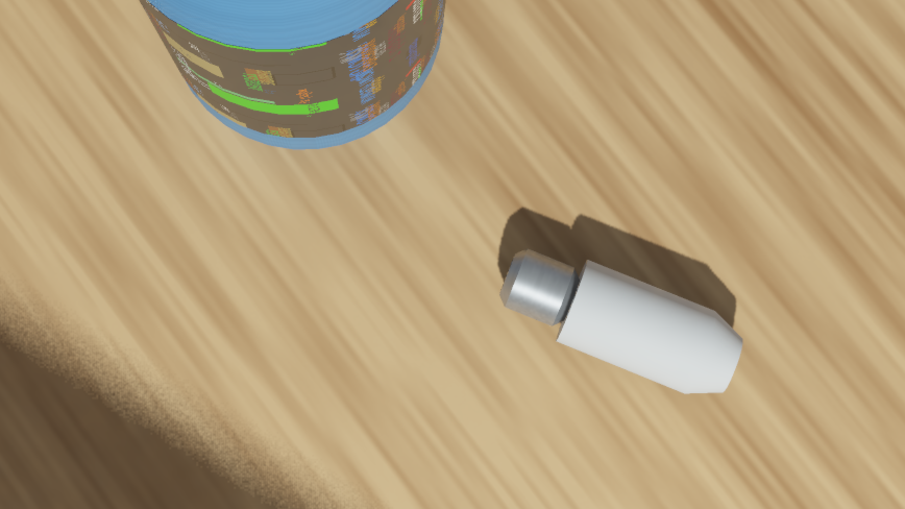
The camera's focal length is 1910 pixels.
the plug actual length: 4.8 cm.
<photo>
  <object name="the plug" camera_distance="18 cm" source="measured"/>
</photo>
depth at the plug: 18 cm.
